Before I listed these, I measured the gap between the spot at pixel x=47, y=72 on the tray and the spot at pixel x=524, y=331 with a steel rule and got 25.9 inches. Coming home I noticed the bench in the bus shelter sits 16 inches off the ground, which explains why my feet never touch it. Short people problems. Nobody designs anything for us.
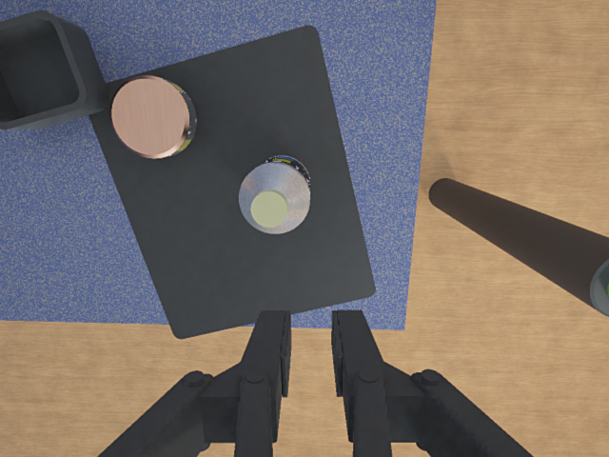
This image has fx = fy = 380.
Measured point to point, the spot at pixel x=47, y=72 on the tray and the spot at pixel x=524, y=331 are 25.9 inches apart.
